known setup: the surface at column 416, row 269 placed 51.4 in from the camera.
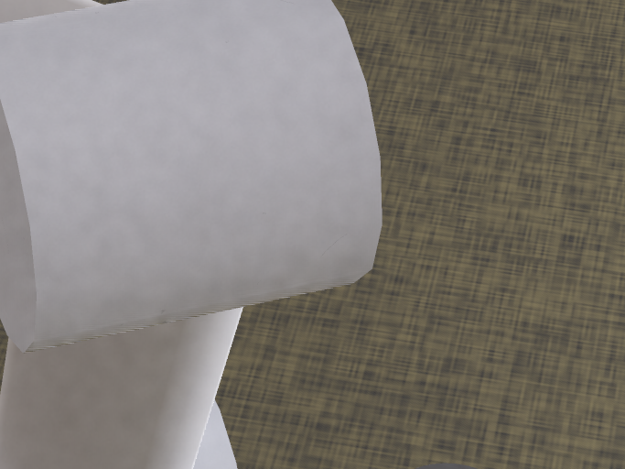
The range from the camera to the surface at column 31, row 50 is 26.8 in.
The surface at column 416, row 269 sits 51.4 in from the camera.
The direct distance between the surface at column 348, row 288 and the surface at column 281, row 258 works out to 23.4 in.
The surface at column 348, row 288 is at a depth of 50.9 in.
